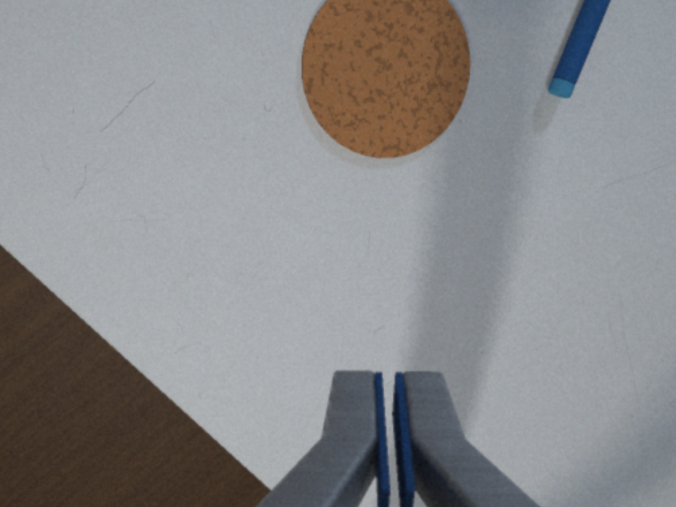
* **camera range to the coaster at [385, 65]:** 14 inches
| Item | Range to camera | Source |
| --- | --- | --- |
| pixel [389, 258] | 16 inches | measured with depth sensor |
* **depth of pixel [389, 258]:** 16 inches
